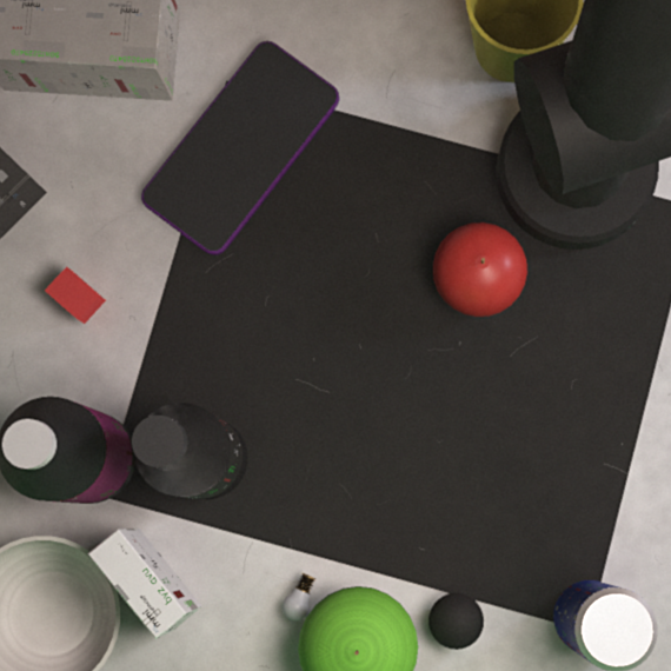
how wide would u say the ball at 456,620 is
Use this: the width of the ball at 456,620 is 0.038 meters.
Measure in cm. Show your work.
Actual size ≈ 3.8 cm (from the question)
No estimate is needed, so the answer is 3.8 cm.
